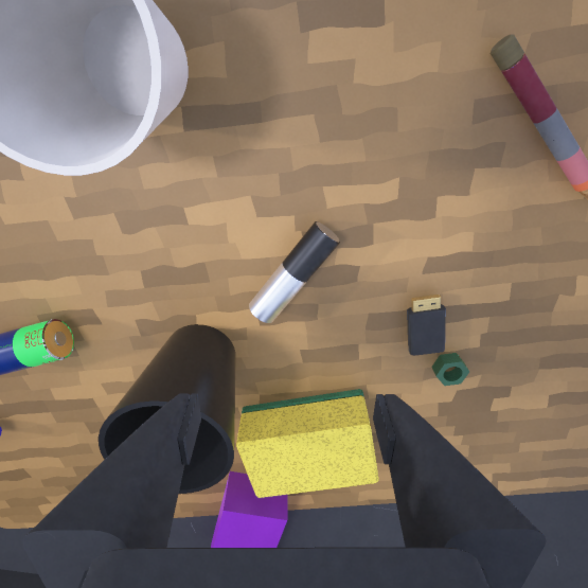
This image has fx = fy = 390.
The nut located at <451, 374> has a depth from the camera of 26.9 cm.
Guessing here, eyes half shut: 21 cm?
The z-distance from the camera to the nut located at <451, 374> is 26.9 cm.
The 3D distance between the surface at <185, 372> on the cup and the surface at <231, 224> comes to 8.6 cm.
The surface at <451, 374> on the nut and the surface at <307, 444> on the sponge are 10.9 cm apart.
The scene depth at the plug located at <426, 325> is 24.5 cm.
